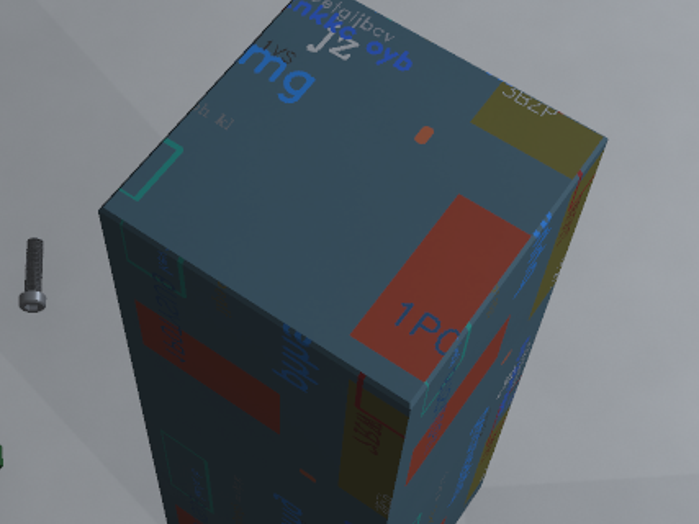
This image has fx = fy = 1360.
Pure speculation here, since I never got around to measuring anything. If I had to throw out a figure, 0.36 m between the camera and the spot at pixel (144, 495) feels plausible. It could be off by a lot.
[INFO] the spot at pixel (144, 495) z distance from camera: 0.44 m
